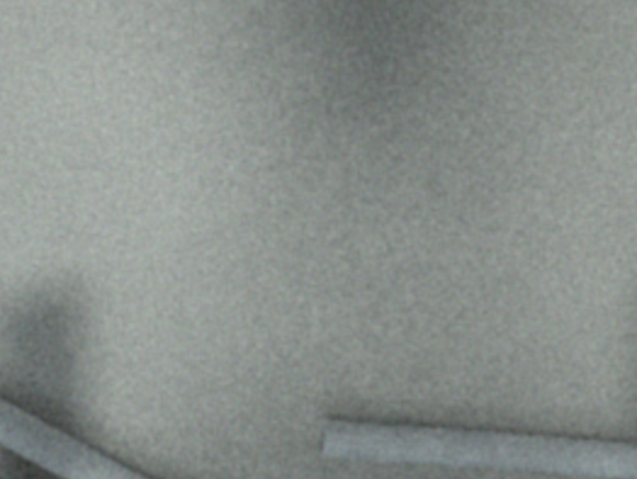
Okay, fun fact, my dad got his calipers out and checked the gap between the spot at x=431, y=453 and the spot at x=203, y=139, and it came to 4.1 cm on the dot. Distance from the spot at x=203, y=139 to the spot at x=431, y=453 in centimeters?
4.1 cm

